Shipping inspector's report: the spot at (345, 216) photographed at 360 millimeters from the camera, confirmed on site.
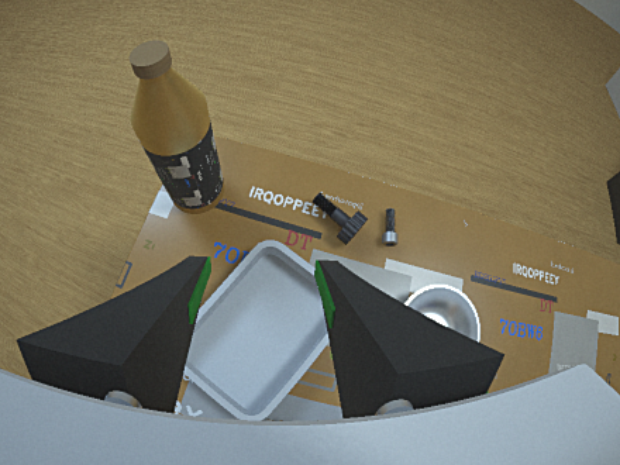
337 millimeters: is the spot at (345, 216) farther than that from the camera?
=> Yes.
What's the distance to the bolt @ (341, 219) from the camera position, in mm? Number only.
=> 359
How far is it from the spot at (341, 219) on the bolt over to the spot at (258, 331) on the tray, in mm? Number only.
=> 148
